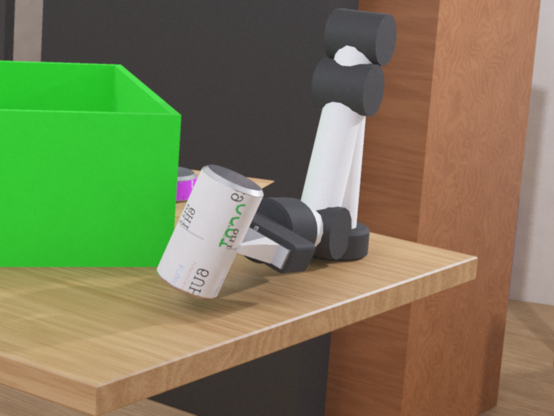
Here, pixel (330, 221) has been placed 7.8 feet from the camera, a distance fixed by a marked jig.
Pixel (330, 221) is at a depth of 7.8 feet.
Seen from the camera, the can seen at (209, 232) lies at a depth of 6.8 feet.
